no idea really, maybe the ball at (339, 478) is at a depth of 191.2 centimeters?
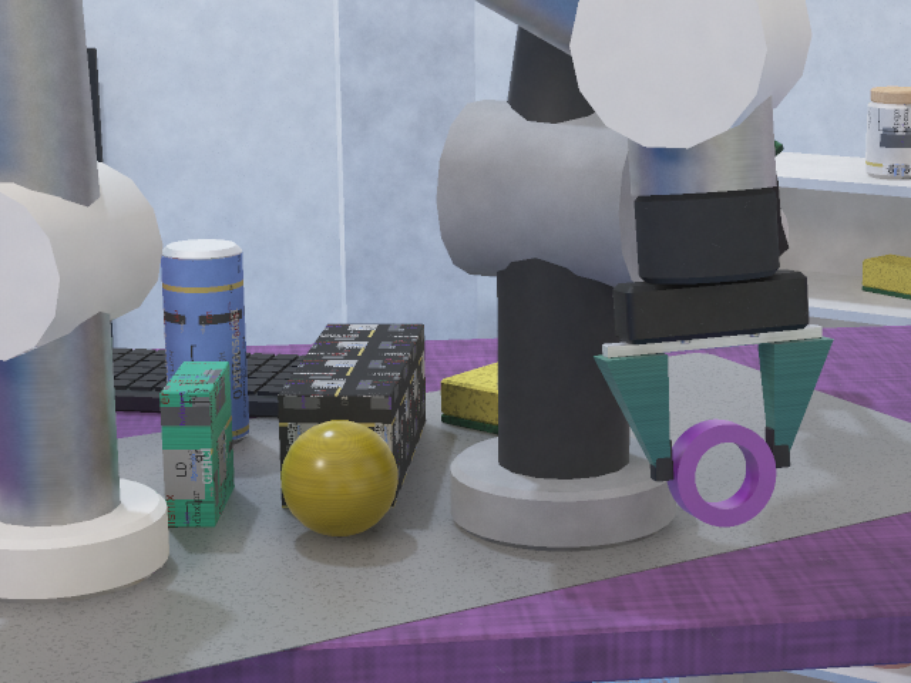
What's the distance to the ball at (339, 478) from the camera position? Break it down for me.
True span ≈ 6.5 cm
Edge pixels: (298, 519), (380, 437)
Span in pixels = sqrt((380 - 298)^2 + (519 - 437)^2) = 116 px
Focal length ≈ 1870 px
Depth = focal length * true span / span in pixels = 1870 * 6.5 / 116 = 104.8 cm
